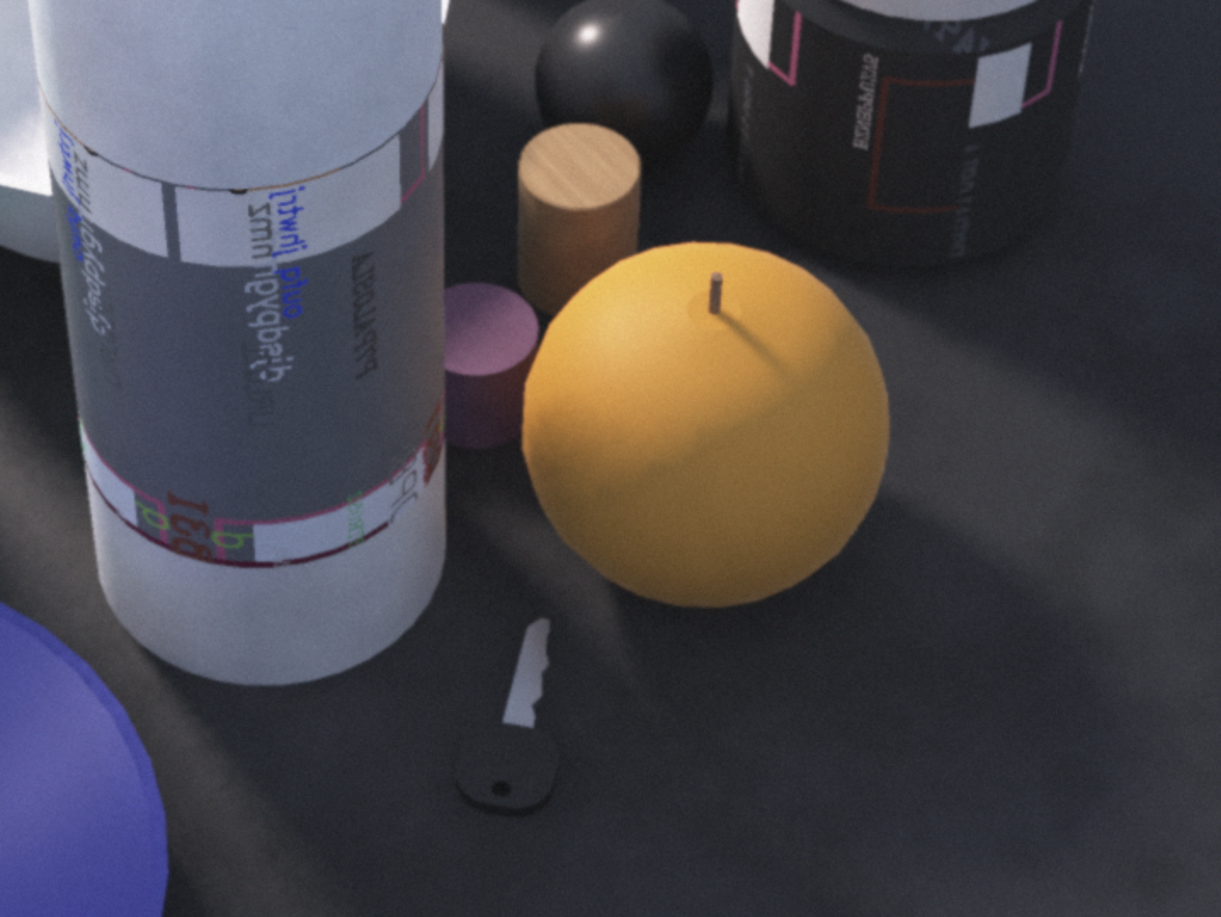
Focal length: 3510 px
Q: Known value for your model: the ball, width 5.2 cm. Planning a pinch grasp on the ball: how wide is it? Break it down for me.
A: True span = 5.2 cm (your figure)
So the width is 5.2 cm.
